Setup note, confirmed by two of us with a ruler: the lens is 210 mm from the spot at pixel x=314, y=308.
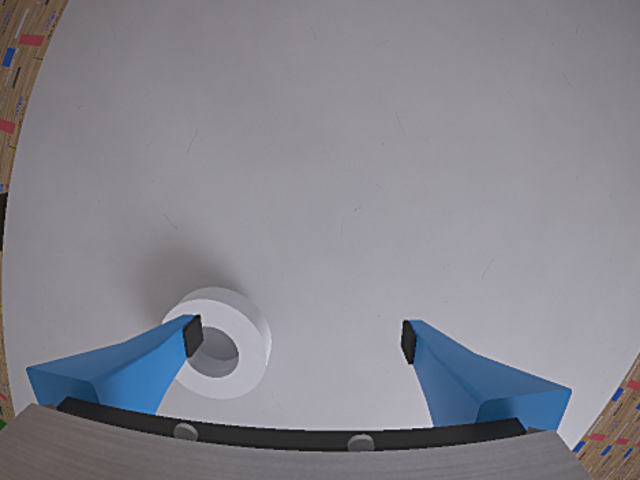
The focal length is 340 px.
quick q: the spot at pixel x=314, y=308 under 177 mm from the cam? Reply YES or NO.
NO
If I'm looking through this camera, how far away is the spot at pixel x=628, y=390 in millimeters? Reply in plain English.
It's 1061 mm away.
